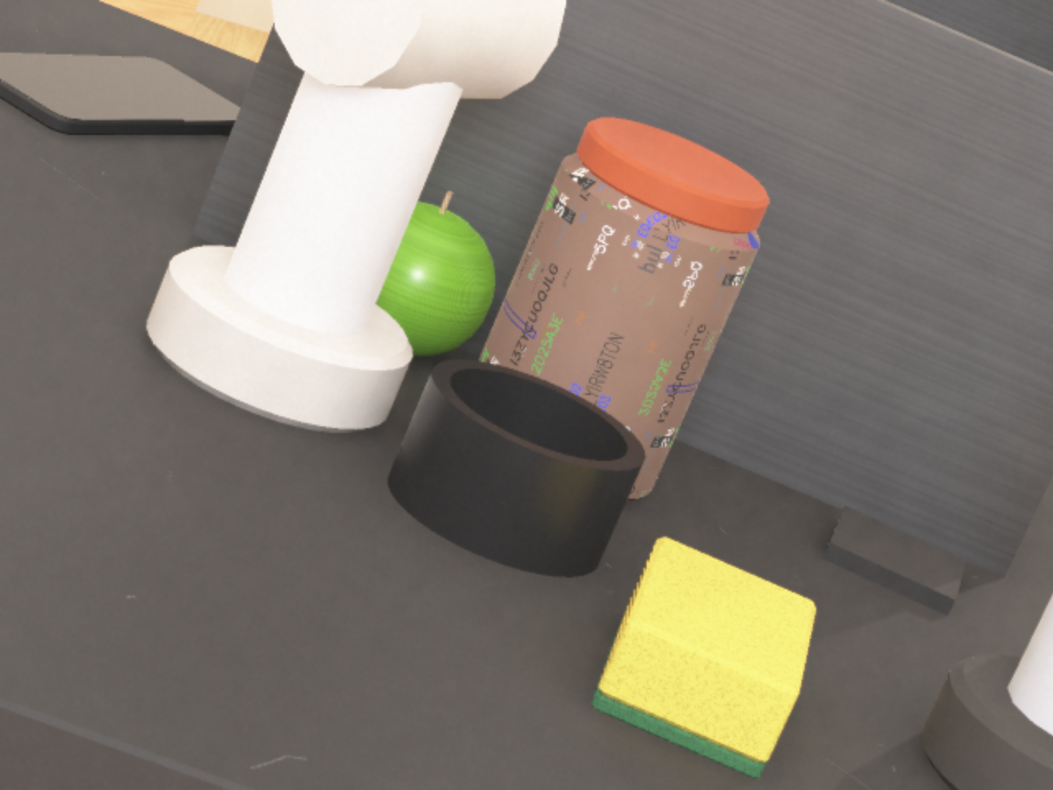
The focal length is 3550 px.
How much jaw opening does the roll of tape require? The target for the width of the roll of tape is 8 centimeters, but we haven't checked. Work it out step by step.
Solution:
Distance: about 139.2 cm
Edges: (410, 424), (619, 513)
Span in the image = sqrt((619 - 410)^2 + (513 - 424)^2) = 227 px
Real span = distance * span in the image / focal length = 139.2 * 227 / 3550 = 8.9 cm
